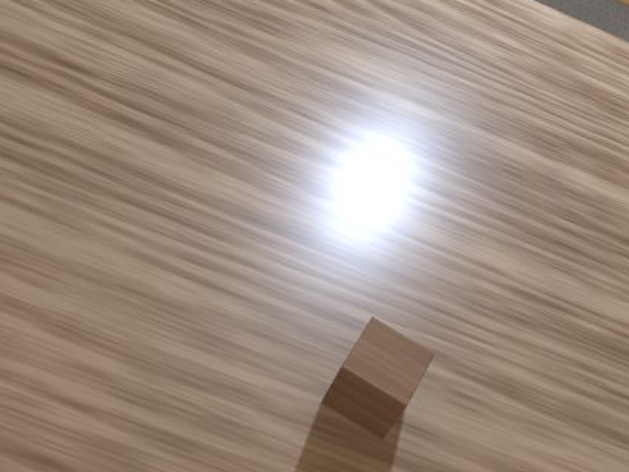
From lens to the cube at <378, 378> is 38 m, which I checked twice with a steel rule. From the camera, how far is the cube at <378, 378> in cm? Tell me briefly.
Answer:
Roughly 38 cm. The 38 m figure must have the wrong number or unit.
